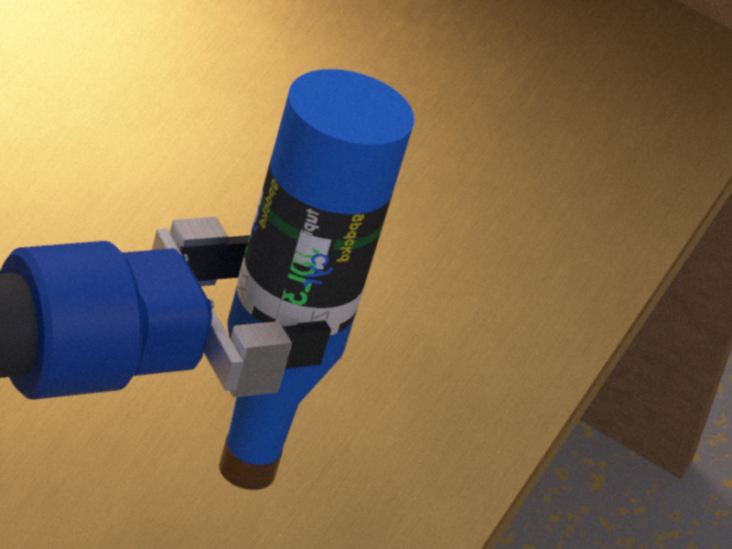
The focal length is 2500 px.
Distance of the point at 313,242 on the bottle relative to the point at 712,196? 490 mm
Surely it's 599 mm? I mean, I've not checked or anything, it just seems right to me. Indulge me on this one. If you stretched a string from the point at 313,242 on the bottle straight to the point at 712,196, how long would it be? Estimated: 490 mm.
